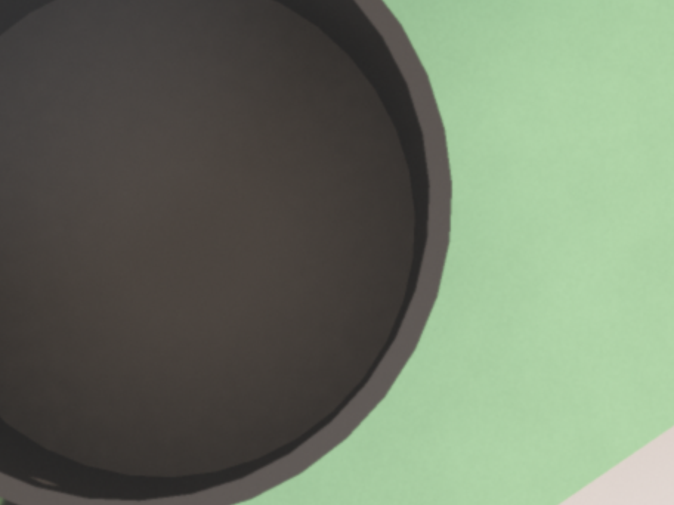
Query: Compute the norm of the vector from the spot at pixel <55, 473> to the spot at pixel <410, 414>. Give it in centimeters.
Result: 7
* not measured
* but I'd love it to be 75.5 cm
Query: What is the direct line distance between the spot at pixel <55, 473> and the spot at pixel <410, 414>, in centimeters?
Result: 7
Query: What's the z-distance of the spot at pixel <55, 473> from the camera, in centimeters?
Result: 43
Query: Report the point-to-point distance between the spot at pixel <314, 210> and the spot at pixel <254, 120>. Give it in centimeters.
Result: 1.7
